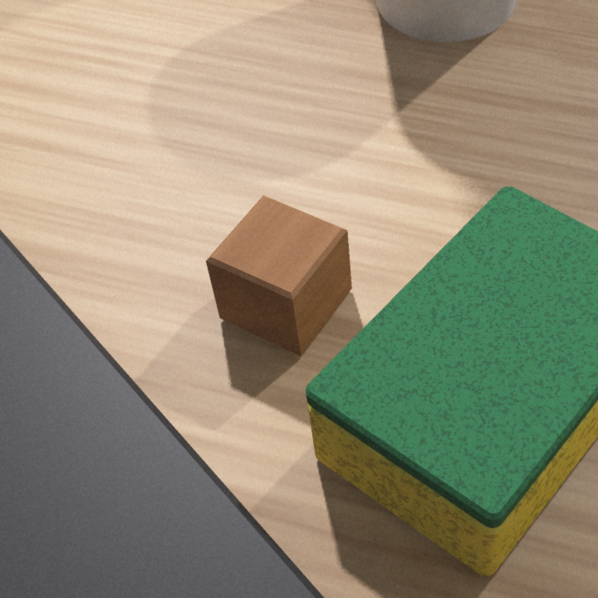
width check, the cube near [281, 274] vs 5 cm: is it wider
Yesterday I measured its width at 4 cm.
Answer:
no
